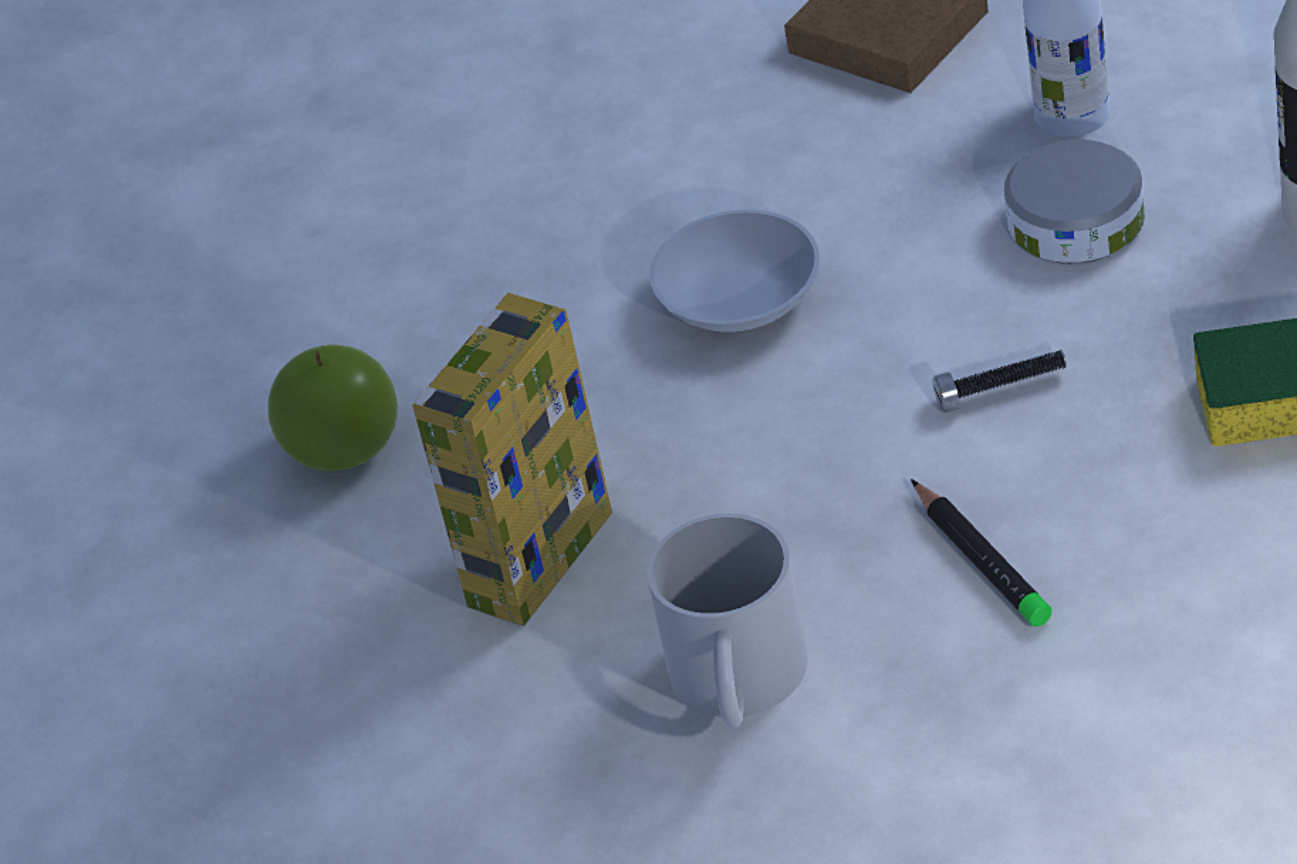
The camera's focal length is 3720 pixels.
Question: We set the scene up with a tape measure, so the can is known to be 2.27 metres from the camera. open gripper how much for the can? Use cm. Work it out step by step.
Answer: Distance = 227.0 cm (given)
Opposite edges: (1006, 210), (1142, 193)
Size in the image = √((1142 - 1006)² + (210 - 193)²) = 137 px
Real size = distance · size in the image / focal length = 227.0 · 137 / 3720 = 8.4 cm
